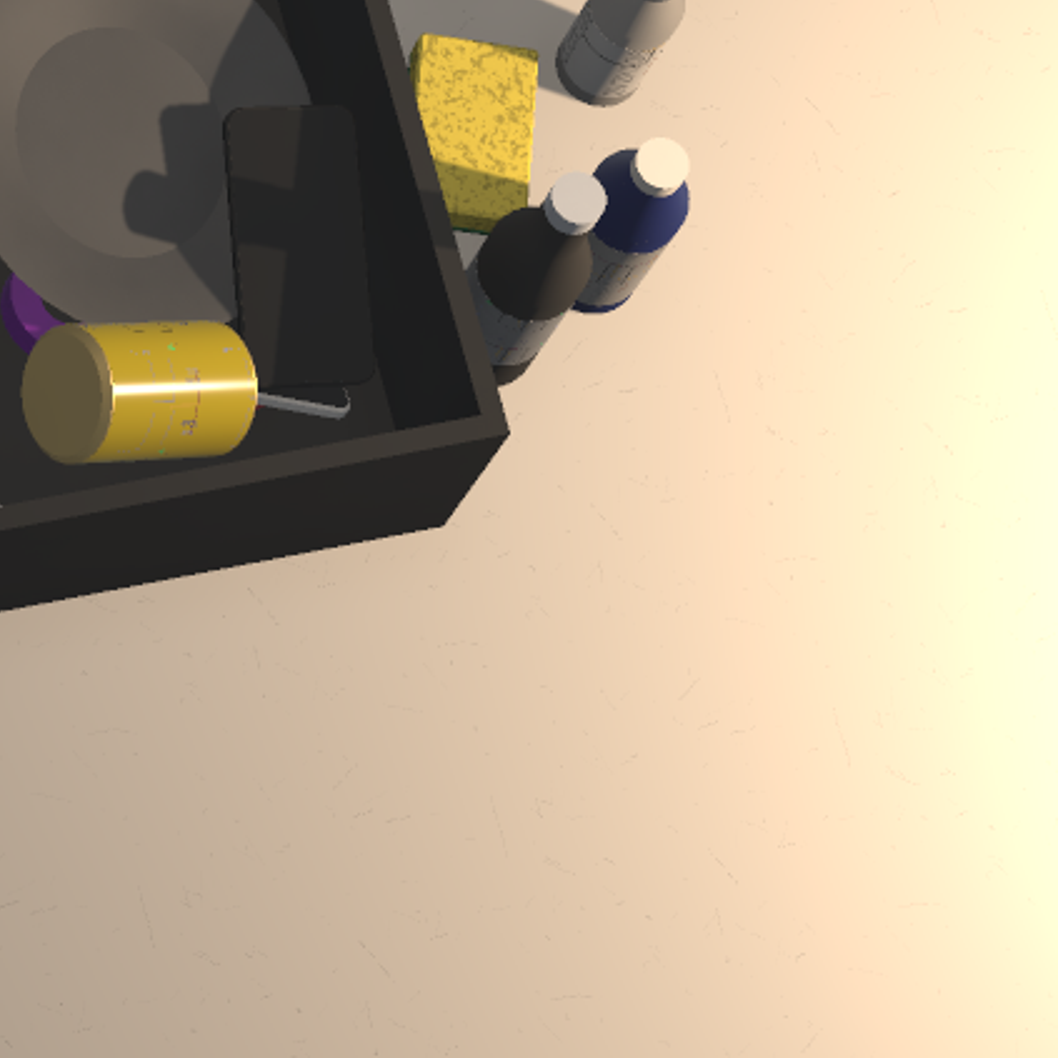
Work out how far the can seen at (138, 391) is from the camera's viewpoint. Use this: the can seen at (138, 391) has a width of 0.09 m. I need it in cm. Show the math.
Actual size = 9.0 cm, as given
Opposite edges: (136, 323), (143, 458)
Size in pixels = sqrt((143 - 136)^2 + (458 - 323)^2) = 135 px
Focal length: about 5300 px
Depth = focal length * actual size / size in pixels = 5300 * 9.0 / 135 = 353.3 cm
